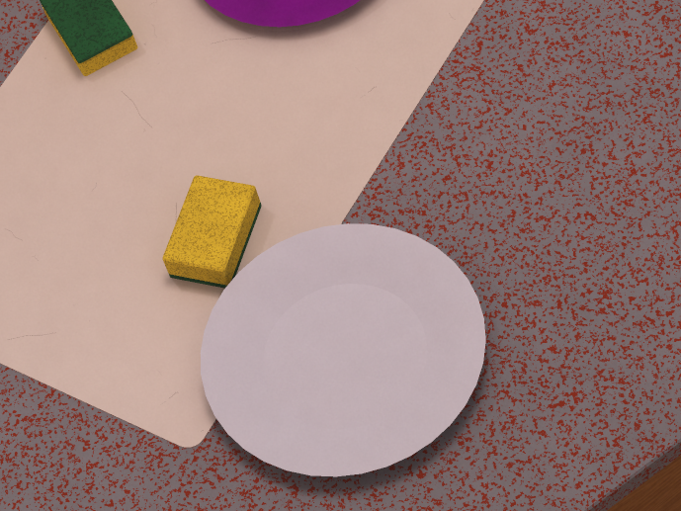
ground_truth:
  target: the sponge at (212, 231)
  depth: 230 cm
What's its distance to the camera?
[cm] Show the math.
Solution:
Distance from the camera ≈ 230.0 cm (your figure)
No estimate is needed, so the answer is 230.0 cm.
